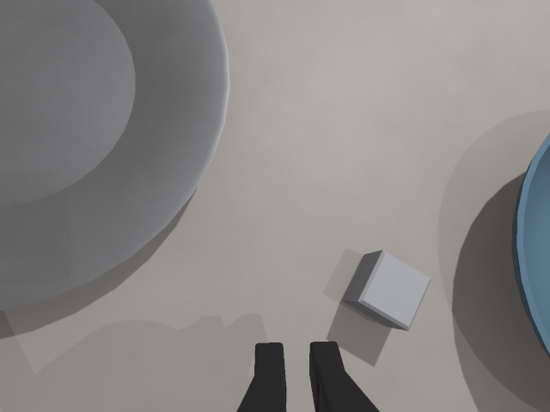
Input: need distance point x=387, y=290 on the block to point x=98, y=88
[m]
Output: 0.158 m.
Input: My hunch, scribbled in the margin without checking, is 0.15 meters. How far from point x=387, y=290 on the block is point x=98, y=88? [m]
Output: 0.158 m.
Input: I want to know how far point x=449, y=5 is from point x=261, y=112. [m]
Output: 0.13 m.
